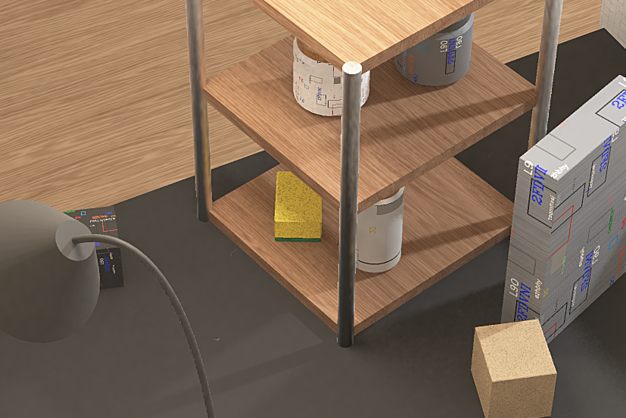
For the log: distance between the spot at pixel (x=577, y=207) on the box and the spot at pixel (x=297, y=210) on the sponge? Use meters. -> roughly 0.37 m
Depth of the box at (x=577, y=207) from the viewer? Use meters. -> Its depth is about 2.02 m.
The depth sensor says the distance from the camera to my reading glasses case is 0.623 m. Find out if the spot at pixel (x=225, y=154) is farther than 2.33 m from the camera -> yes
